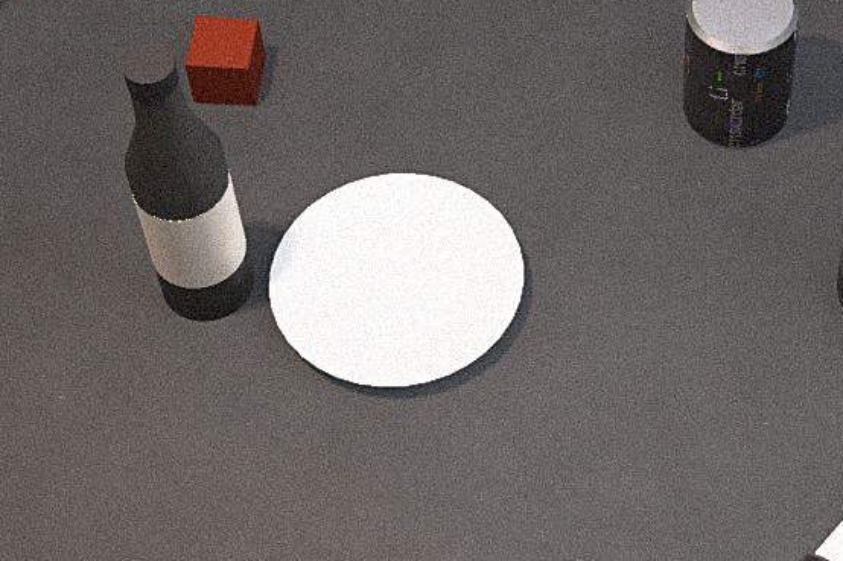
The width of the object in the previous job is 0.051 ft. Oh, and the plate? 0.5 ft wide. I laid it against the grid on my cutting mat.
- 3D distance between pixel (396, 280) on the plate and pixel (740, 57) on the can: 0.8 ft
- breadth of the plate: 0.5 ft
